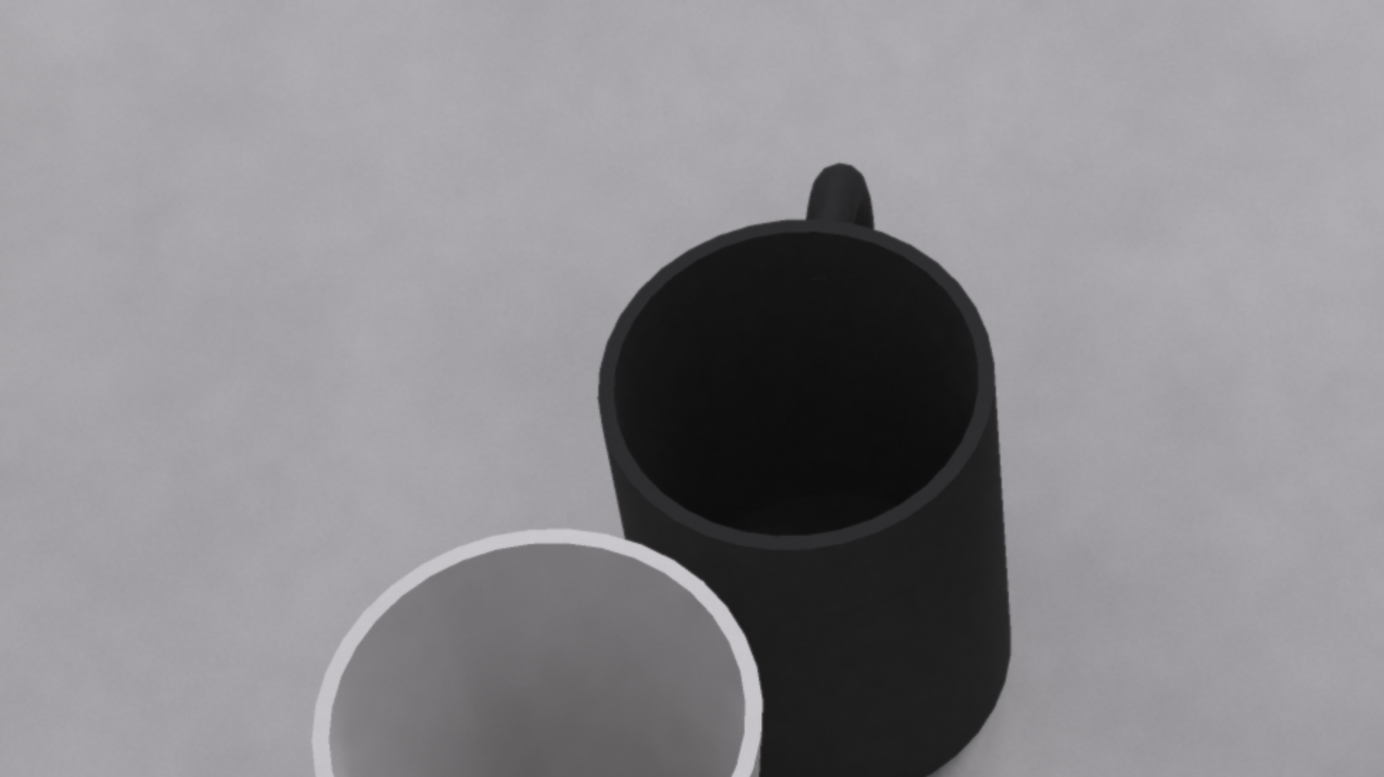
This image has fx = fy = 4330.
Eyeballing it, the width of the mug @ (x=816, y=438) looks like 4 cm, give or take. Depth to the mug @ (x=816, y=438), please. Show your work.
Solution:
Actual size ≈ 6.5 cm
Opposite edges: (688, 570), (997, 409)
Size in the image = √((997 − 688)² + (570 − 409)²) = 348 px
Distance = focal length × actual size / size in the image = 4330 × 6.5 / 348 = 80.9 cm
